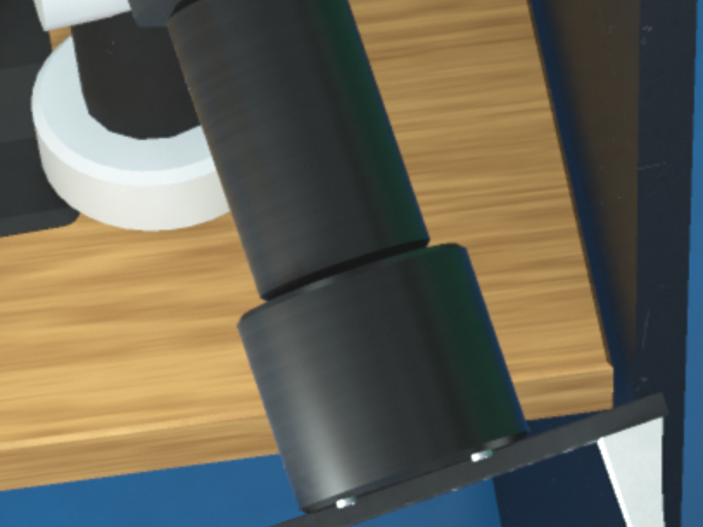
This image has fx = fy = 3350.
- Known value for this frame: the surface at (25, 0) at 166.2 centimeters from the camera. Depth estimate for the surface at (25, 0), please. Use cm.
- 166.2 centimeters
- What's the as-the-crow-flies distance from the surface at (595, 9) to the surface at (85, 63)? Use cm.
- 23.7 centimeters
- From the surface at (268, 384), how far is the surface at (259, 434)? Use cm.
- 57.5 centimeters
